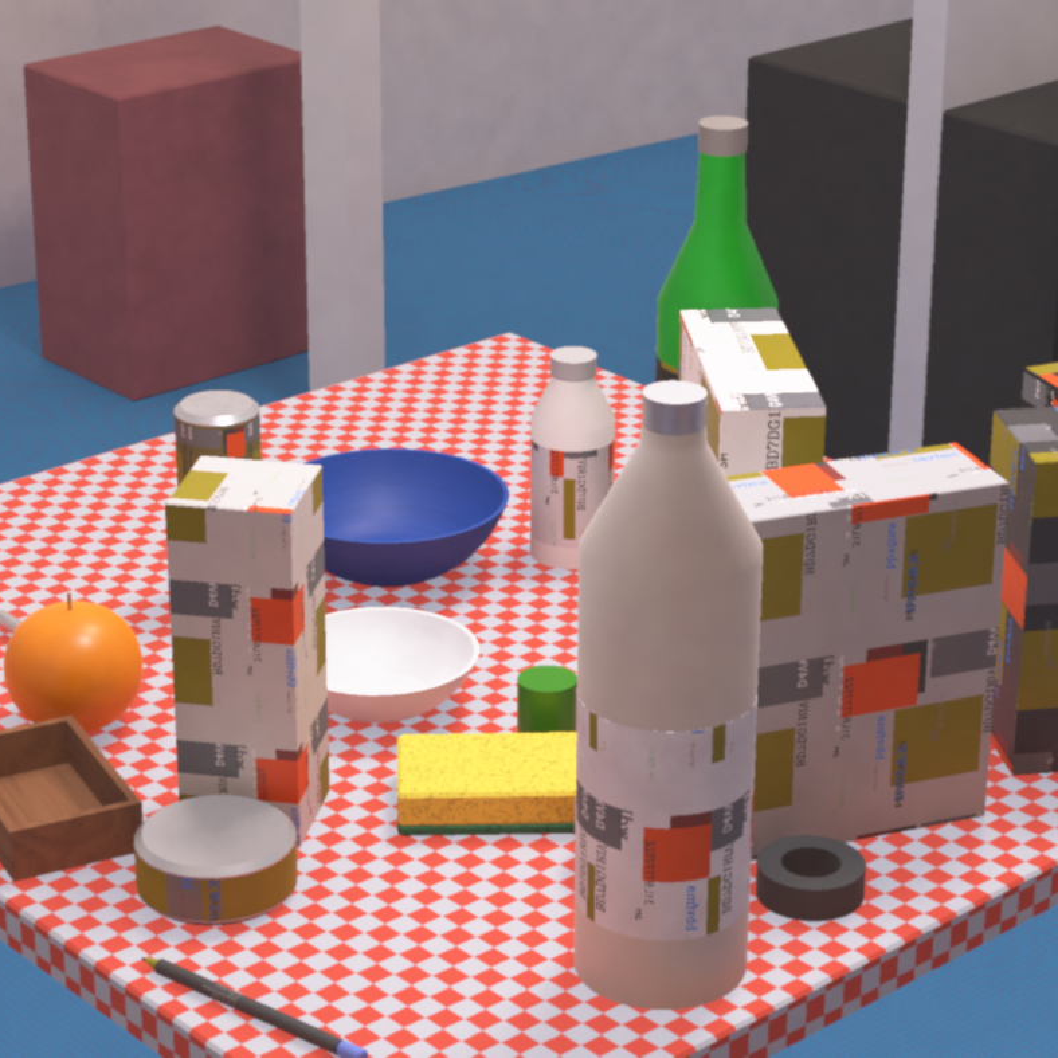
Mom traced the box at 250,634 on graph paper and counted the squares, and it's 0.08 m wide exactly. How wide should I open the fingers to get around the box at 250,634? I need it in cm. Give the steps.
Physical size = 8.0 cm (your figure)
No estimate is needed, so the answer is 8.0 cm.
